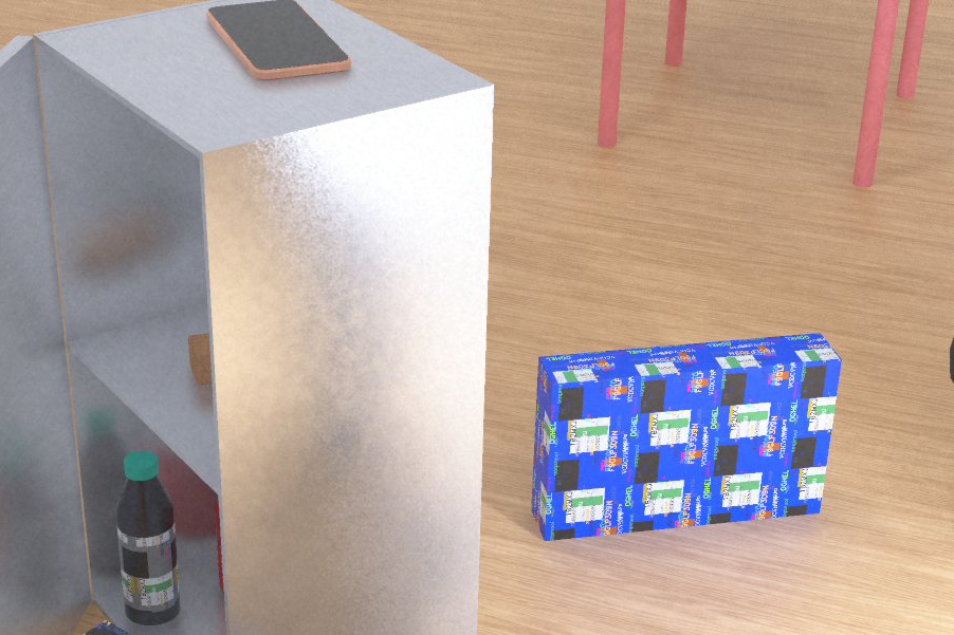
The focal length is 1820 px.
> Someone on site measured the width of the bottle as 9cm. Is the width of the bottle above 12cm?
No.
